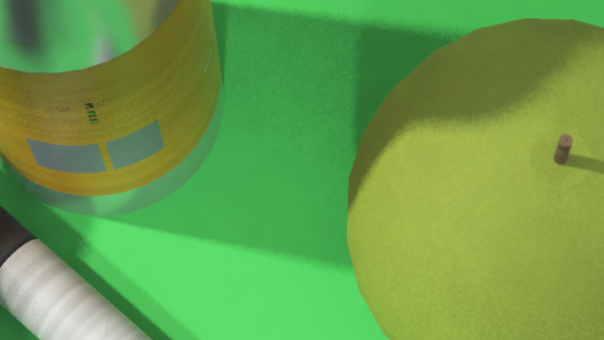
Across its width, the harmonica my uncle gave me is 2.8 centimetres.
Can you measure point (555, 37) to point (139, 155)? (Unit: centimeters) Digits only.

9

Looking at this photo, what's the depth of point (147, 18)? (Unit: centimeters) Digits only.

38.1

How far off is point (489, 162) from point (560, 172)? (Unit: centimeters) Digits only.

1.3

